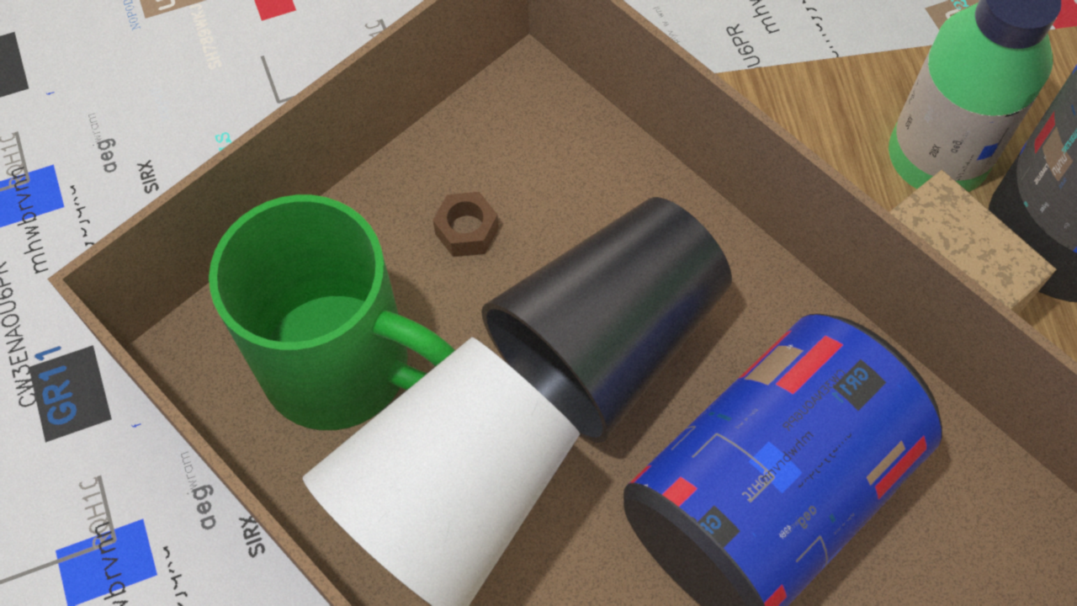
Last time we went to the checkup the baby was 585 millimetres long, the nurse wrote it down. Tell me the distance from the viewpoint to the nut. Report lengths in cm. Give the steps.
Real size ≈ 2.9 cm
Edges: (434, 227), (498, 221)
Size in pixels = √((498 - 434)² + (227 - 221)²) = 64 px
Focal length ≈ 1220 px
Depth = focal length · real size / size in pixels = 1220 · 2.9 / 64 = 55.3 cm
